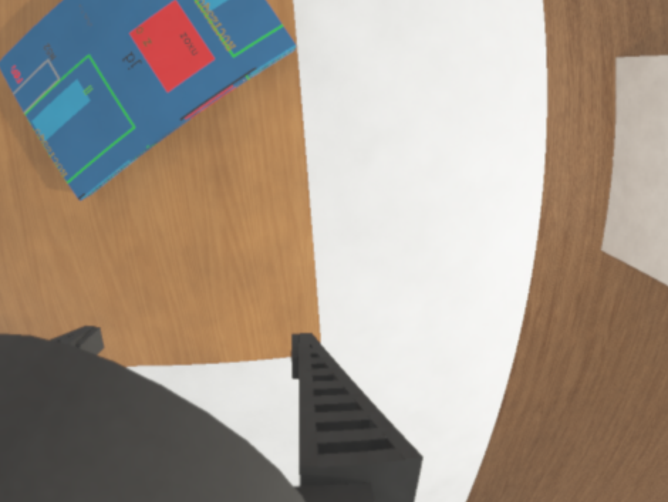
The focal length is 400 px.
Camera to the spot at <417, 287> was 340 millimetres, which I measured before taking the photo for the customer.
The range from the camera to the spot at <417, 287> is 340 millimetres.
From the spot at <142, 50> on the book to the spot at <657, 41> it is 1688 millimetres.
